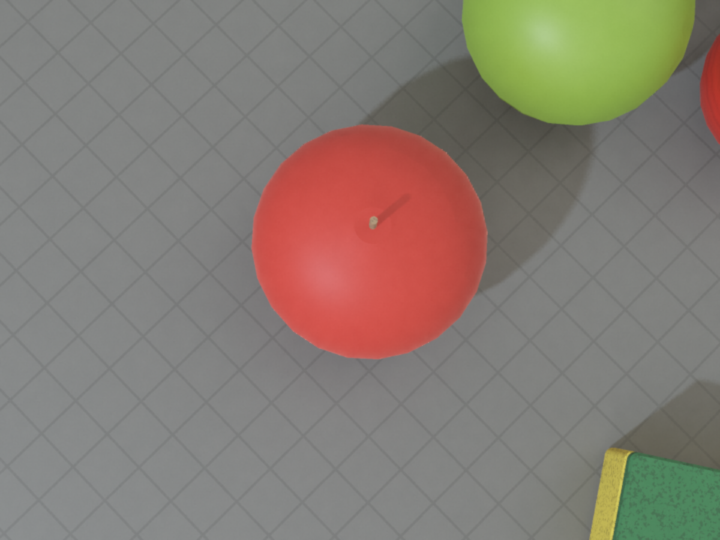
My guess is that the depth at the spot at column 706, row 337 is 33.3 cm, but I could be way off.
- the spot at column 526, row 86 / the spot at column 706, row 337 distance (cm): 12.6
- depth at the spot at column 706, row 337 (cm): 42.1
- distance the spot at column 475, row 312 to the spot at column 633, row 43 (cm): 11.9
